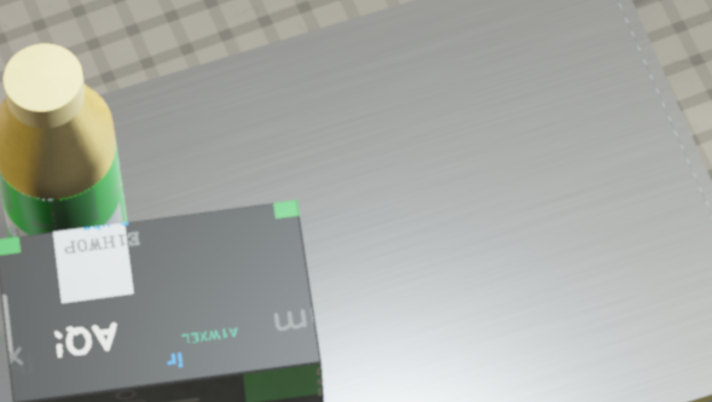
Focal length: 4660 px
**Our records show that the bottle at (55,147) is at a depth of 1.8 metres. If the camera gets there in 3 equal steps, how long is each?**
0.6 metres

